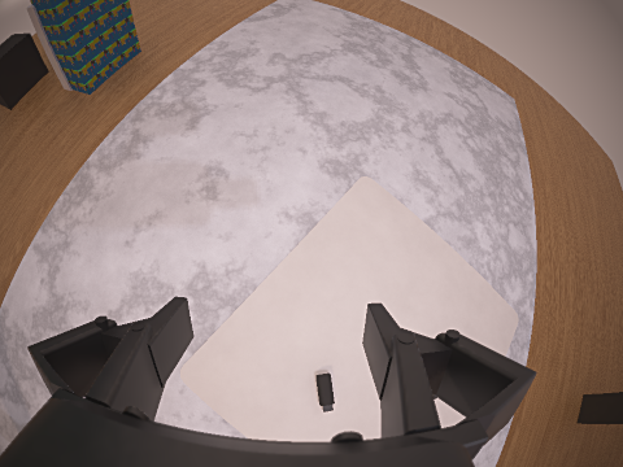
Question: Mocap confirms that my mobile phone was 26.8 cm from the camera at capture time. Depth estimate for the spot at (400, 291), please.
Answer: approx. 39.2 cm

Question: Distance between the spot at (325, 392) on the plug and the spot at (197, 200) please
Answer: approx. 32 cm

